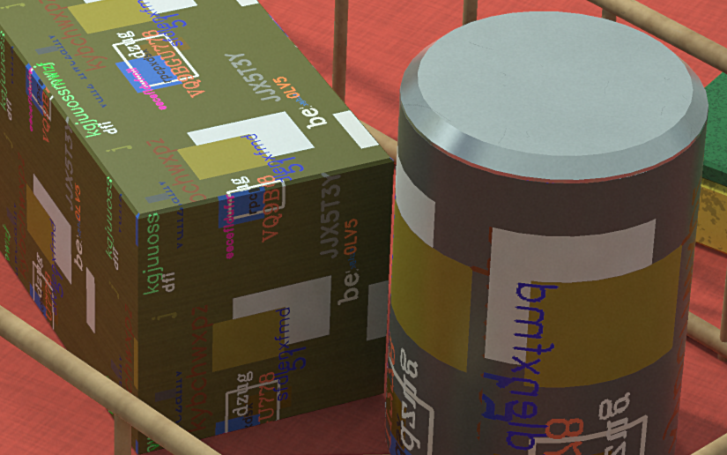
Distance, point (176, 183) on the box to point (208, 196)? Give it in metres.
0.009
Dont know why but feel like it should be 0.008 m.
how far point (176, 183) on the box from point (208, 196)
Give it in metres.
0.009
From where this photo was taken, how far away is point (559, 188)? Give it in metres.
0.89
